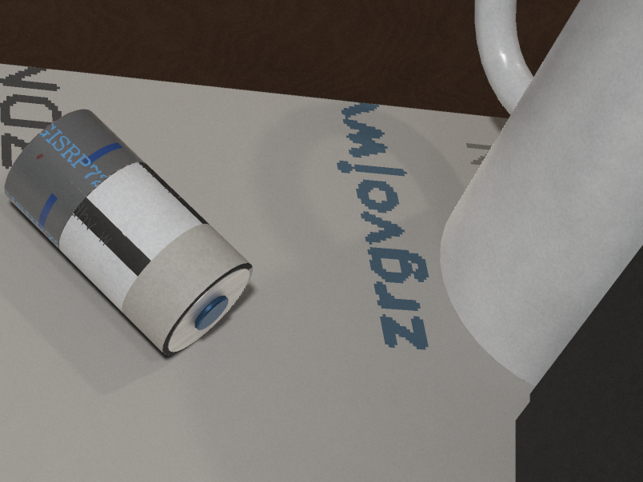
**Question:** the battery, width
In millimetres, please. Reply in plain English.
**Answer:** Around 25 mm, I'd say.

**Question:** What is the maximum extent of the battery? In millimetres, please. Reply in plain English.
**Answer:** Maybe 54 mm.

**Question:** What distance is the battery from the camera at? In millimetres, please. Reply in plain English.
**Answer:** 355 mm.

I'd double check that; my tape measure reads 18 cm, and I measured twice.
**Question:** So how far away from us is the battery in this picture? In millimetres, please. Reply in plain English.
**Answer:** The depth is 180 mm.

